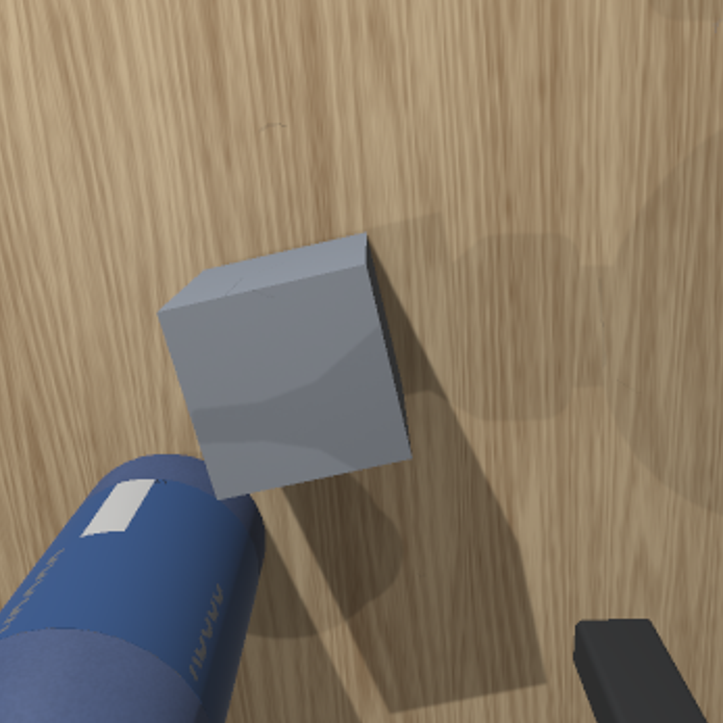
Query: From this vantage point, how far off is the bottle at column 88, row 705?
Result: The bottle at column 88, row 705 sits about 12.4 cm away.
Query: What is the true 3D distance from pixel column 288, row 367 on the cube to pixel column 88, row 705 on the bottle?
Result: The distance is about 6.9 cm.
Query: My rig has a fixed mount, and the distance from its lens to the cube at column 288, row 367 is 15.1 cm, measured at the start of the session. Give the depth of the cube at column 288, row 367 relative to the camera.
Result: 15.1 cm from the camera.
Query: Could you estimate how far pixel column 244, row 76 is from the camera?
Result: That's 17.4 cm.
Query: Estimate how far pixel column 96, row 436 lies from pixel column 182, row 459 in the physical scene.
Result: 2.5 cm
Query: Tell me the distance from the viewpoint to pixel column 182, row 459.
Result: Depth: 20.4 cm.
